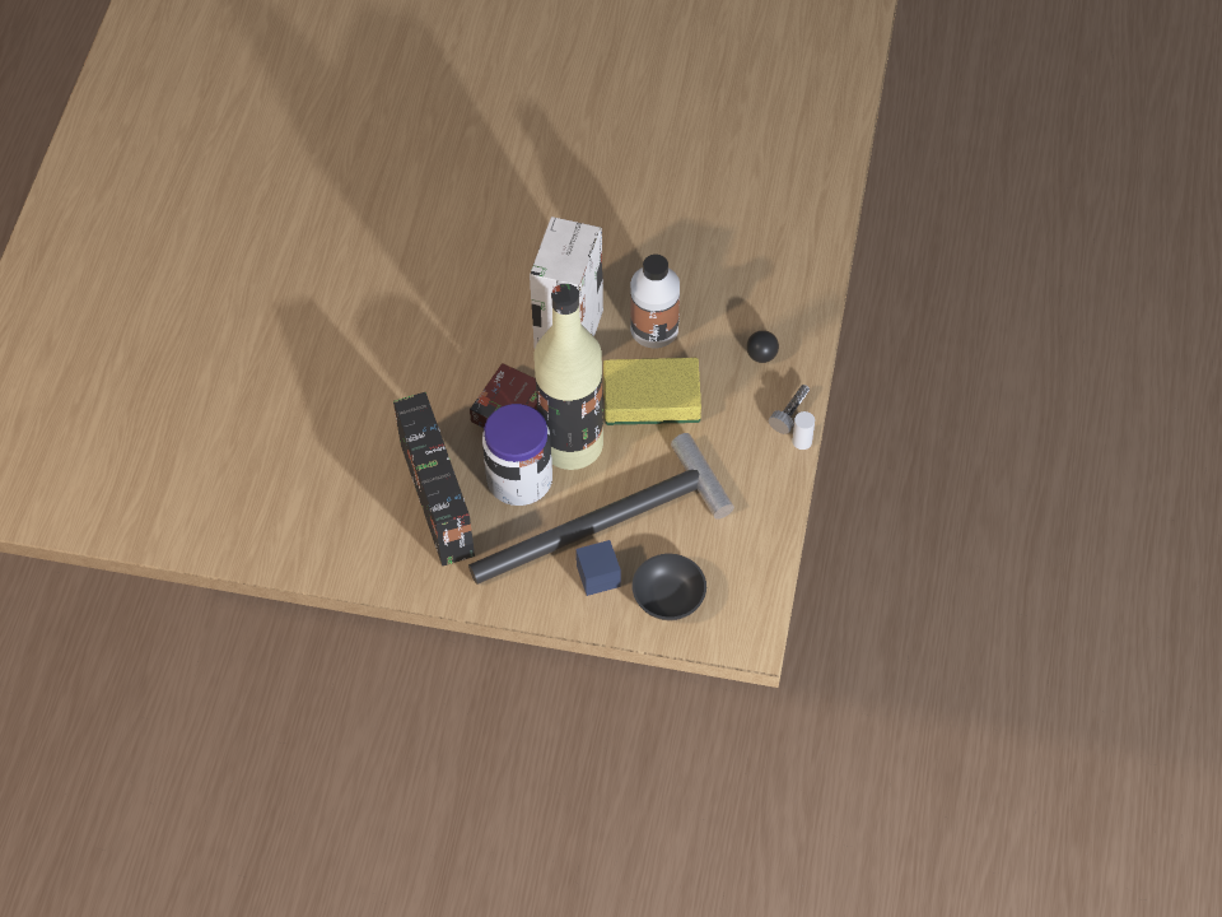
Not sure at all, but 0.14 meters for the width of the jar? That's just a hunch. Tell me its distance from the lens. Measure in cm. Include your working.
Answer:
Physical size ≈ 7.5 cm
Edge pixels: (484, 456), (550, 452)
Apparent size = √((550 - 484)² + (456 - 452)²) = 66 px
Focal length ≈ 2190 px
Depth = focal length × physical size / apparent size = 2190 × 7.5 / 66 = 248.9 cm
